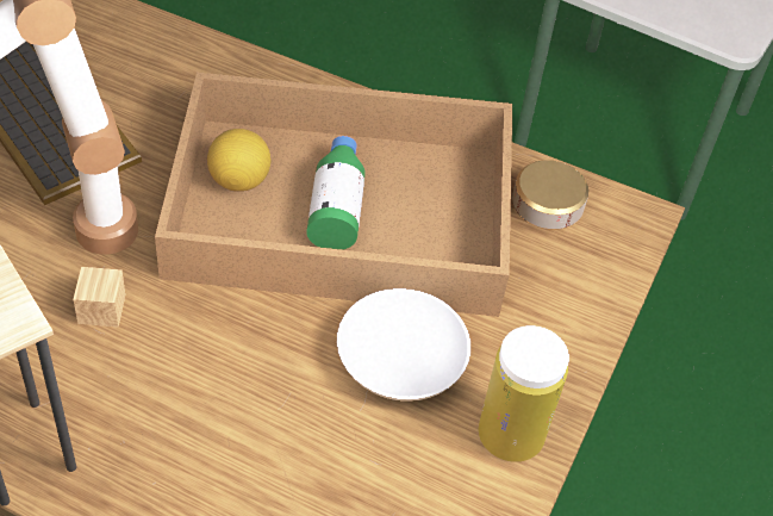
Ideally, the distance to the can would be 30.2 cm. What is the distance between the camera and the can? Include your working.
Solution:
Physical span ≈ 8.3 cm
Endpoints: (514, 185), (585, 203)
Span in pixels = sqrt((585 - 514)^2 + (203 - 185)^2) = 73 px
Focal length ≈ 1250 px
Depth = focal length * physical span / span in pixels = 1250 * 8.3 / 73 = 142.1 cm
